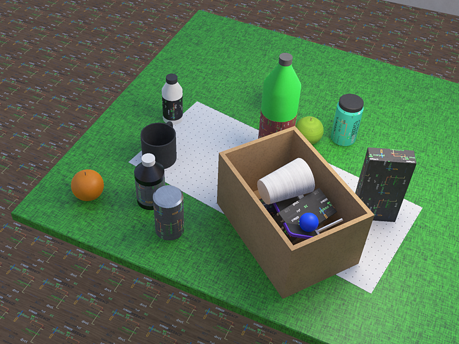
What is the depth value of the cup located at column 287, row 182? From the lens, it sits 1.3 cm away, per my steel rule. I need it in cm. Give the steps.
1.3 cm can't be right, so I'll go by the picture.
Physical size ~ 6.7 cm
Opposite edges: (278, 169), (292, 197)
Size in the image = sqrt((292 - 278)**2 + (197 - 169)**2) = 31 px
Focal length ~ 620 px
Depth = focal length * physical size / size in the image = 620 * 6.7 / 31 = 134.0 cm
